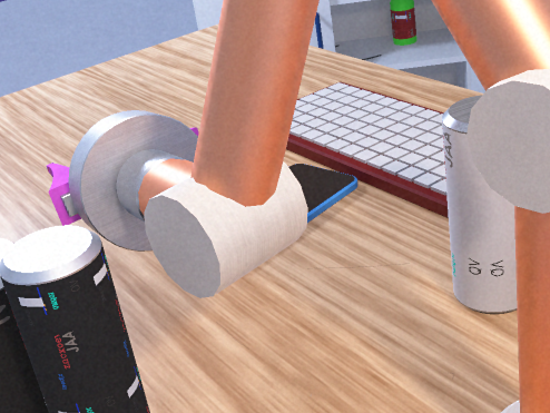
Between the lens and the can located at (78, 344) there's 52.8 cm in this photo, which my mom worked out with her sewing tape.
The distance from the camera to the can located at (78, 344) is 52.8 cm.
